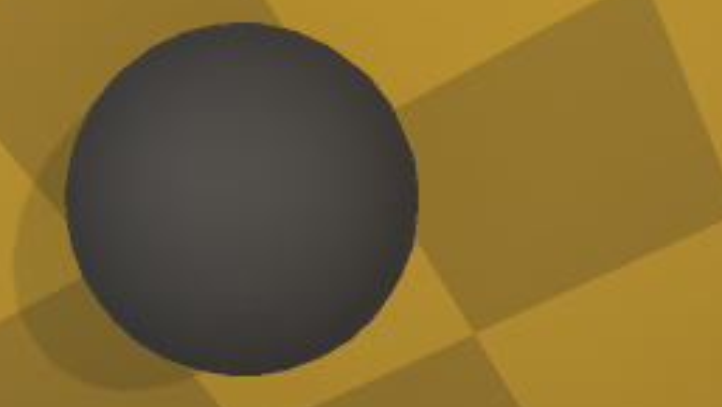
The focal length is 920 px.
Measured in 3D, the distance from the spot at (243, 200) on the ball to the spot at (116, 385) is 10 centimetres.
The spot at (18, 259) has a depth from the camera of 18 centimetres.
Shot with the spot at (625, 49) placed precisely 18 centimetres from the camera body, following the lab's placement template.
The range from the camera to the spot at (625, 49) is 18 centimetres.
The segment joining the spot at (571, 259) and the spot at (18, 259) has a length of 12 centimetres.
